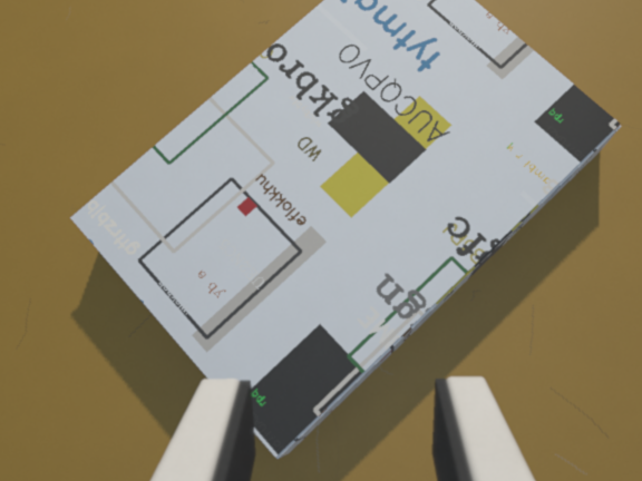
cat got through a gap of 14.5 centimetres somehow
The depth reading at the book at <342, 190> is 29.1 centimetres.
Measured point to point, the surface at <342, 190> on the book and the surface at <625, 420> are 16.4 centimetres apart.
